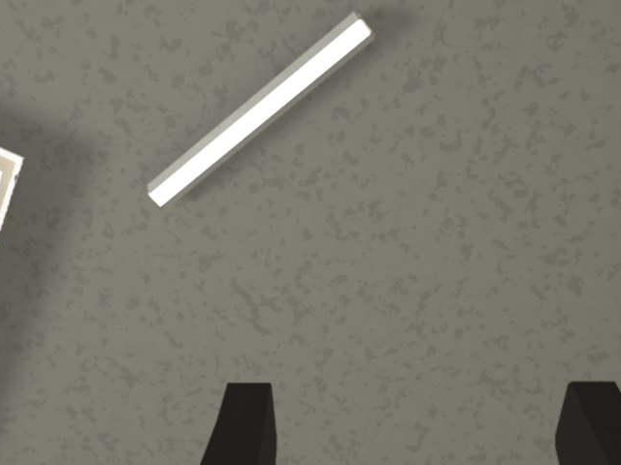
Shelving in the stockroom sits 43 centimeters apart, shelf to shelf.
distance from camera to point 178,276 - 24.1 centimeters
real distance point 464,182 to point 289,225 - 5.7 centimeters
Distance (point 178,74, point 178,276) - 6.7 centimeters
